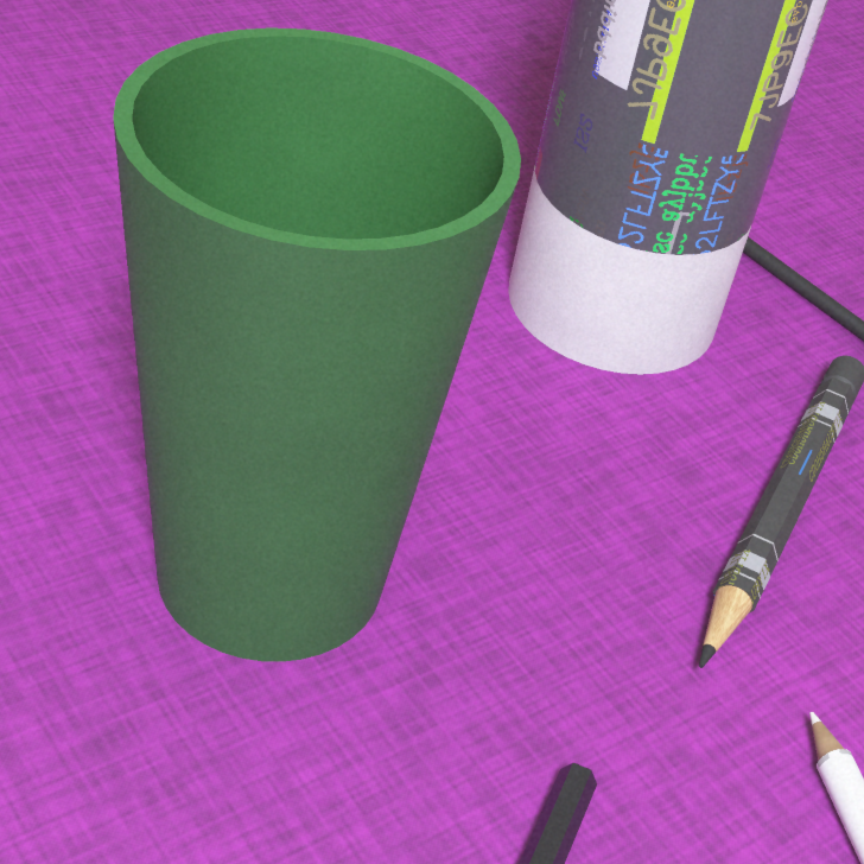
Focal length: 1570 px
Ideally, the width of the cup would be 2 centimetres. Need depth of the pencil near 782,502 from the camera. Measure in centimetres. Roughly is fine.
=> Approx. 38 centimetres
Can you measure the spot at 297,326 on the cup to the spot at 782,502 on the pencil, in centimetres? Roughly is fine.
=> Approx. 16 centimetres
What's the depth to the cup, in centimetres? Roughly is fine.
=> Approx. 26 centimetres
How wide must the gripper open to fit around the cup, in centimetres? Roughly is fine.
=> Approx. 6 centimetres
